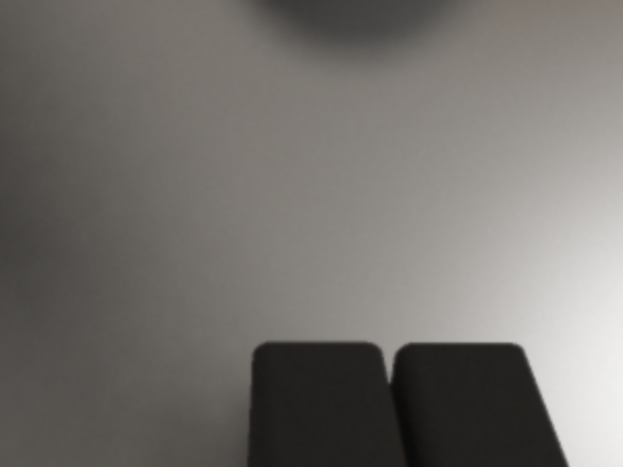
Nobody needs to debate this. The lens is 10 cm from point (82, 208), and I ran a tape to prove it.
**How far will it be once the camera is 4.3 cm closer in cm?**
5.7 cm.

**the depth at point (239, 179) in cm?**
~10.2 cm.

